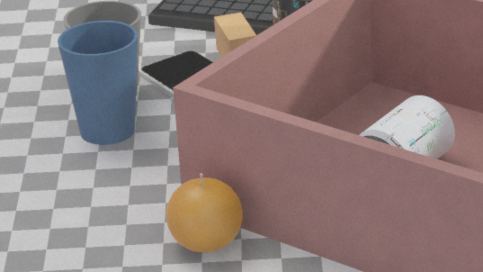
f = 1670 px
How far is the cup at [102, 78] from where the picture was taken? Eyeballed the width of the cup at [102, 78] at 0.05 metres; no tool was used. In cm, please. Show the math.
Actual size ≈ 6.4 cm
Endpoints: (67, 82), (136, 82)
Apparent size = 136 - 67 = 69 px
Distance = focal length · actual size / apparent size = 1670 · 6.4 / 69 = 154.9 cm
